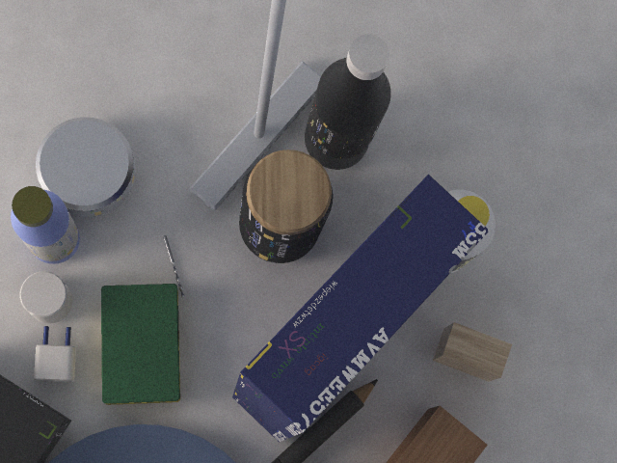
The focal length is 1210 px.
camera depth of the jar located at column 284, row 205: 95.7 centimeters
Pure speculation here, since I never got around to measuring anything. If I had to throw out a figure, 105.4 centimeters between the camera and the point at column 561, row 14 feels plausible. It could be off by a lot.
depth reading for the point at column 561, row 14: 115.6 centimeters
